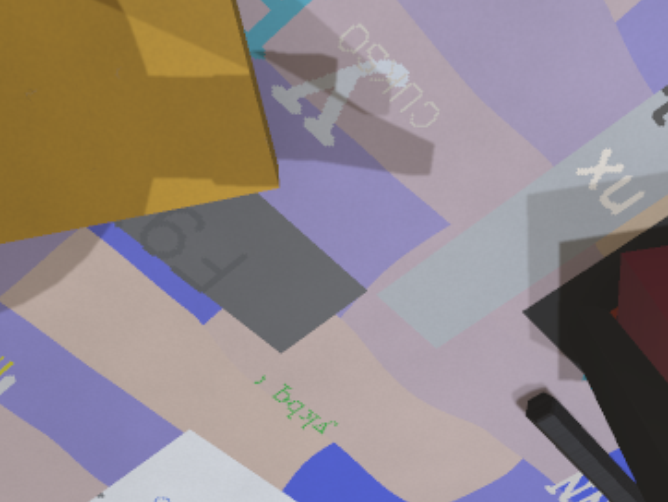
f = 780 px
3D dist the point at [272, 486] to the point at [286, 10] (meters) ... 0.119
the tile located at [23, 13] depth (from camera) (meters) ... 0.115
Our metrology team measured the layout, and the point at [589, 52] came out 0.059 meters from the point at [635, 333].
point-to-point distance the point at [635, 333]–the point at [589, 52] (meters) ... 0.059
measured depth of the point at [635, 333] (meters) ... 0.16
